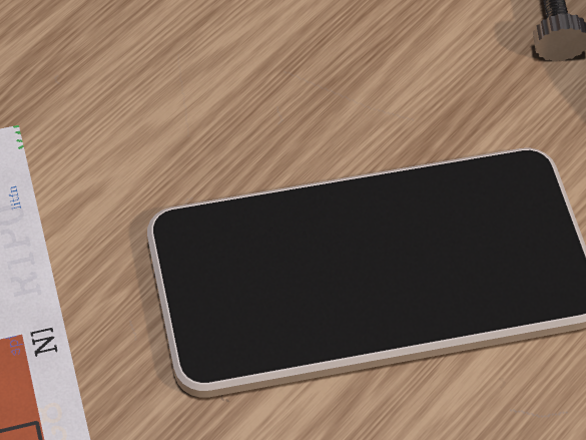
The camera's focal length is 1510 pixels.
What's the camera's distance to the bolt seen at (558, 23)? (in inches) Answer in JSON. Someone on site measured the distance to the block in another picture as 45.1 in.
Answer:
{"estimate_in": 21}
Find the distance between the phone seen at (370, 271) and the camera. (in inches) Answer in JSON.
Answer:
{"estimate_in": 19.3}
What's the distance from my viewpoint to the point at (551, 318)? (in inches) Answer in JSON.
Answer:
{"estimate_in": 19.1}
